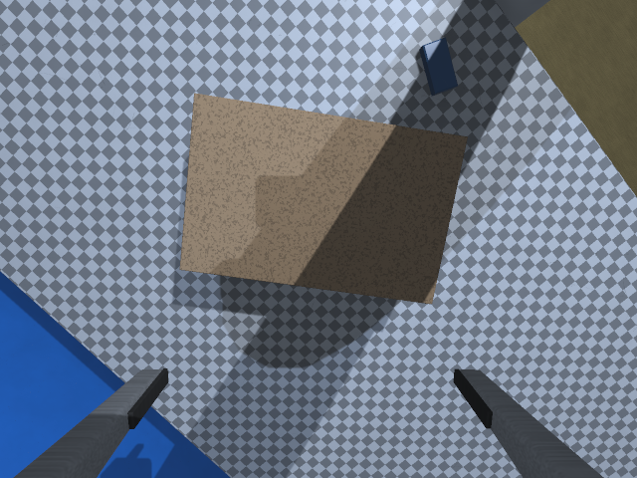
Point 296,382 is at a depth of 40.6 centimeters.
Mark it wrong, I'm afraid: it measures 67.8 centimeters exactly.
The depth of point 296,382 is 67.8 centimeters.
